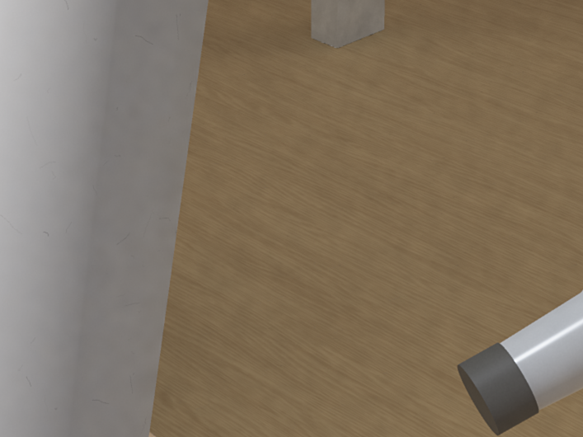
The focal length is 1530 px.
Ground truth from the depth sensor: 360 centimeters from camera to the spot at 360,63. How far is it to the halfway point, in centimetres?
180 cm

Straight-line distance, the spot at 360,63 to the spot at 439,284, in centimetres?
~99.1 cm

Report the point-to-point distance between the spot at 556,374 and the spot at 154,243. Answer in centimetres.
~24 cm

